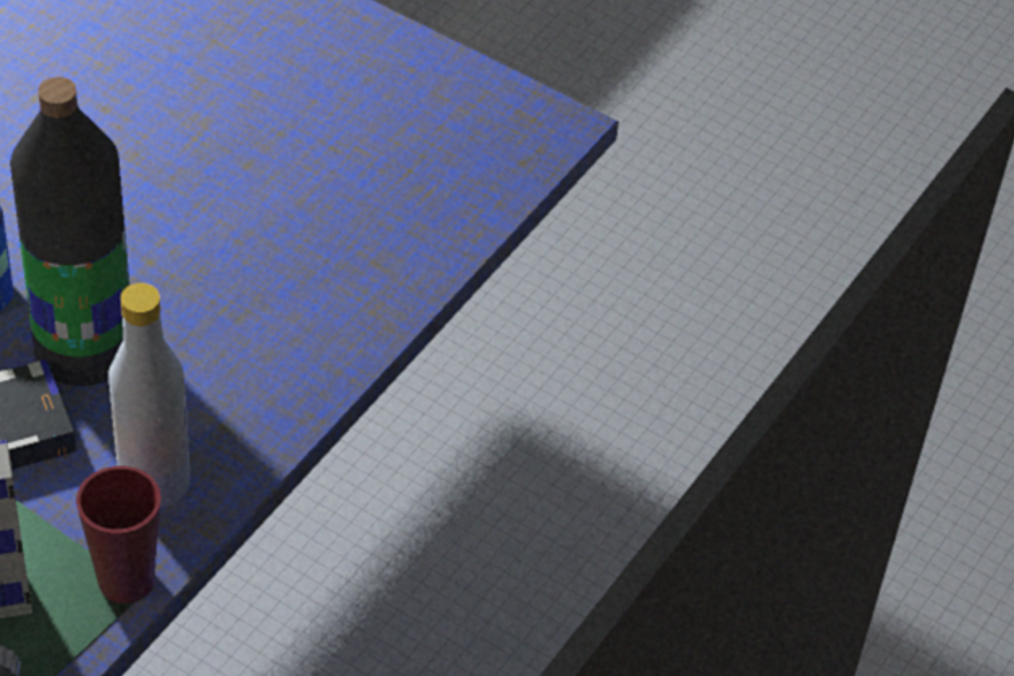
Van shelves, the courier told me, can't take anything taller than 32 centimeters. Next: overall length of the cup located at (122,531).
11 centimeters
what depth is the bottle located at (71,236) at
206 centimeters
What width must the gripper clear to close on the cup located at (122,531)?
6 centimeters
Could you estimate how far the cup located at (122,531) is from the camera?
197 centimeters
